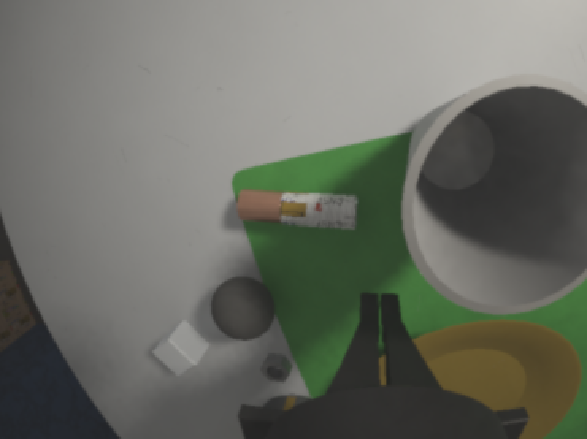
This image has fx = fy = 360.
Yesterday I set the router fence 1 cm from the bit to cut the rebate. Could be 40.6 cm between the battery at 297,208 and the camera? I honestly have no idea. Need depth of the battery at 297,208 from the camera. 19.2 cm.
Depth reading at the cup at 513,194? 14.3 cm.
